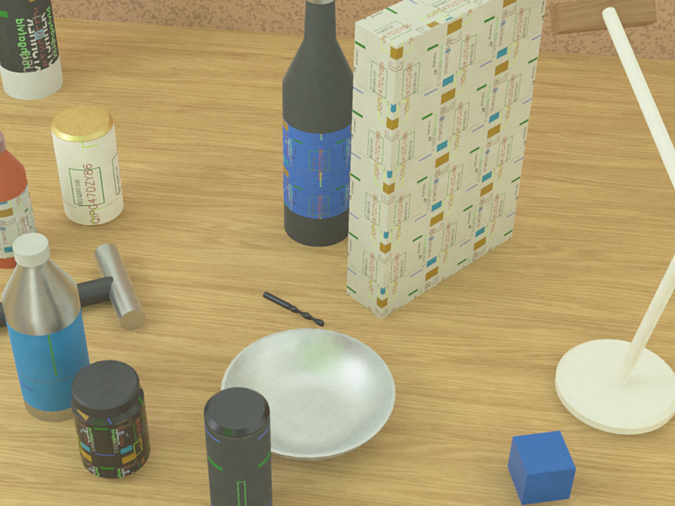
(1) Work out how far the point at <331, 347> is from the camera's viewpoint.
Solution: 1181 millimeters.
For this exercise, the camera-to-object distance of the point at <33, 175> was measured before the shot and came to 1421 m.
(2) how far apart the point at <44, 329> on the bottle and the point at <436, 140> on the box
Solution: 399 millimeters.
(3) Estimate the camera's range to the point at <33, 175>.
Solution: About 1421 millimeters, going by the photo. Is 1421 m a typo?
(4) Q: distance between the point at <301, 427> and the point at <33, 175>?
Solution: 500 millimeters.
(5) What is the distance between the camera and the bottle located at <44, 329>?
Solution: 1059 millimeters.
